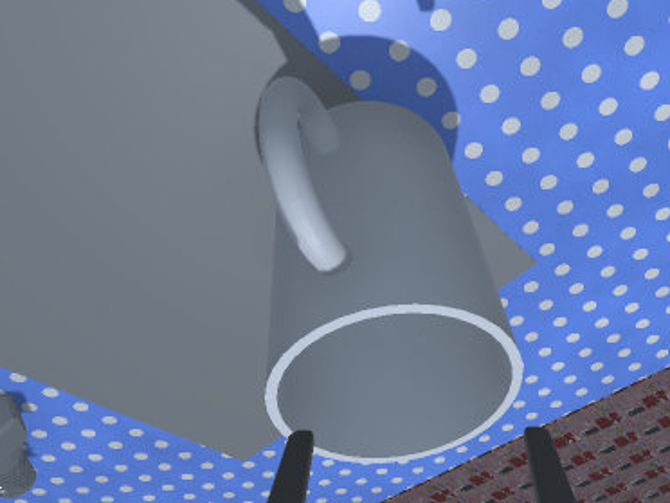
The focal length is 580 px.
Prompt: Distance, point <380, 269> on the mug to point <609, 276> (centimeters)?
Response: 19 centimetres.

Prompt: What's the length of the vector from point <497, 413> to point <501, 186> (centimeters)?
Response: 11 centimetres.

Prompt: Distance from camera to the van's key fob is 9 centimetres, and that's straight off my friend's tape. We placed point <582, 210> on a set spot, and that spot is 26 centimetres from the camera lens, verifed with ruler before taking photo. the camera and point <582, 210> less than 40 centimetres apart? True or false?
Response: True.

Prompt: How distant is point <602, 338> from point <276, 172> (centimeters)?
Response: 25 centimetres.

